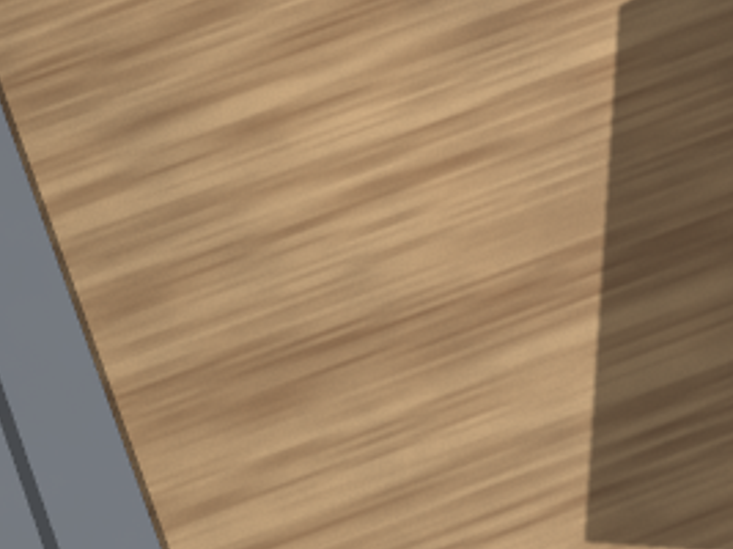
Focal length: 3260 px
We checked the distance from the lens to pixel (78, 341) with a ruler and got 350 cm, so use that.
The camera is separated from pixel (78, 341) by 350 cm.
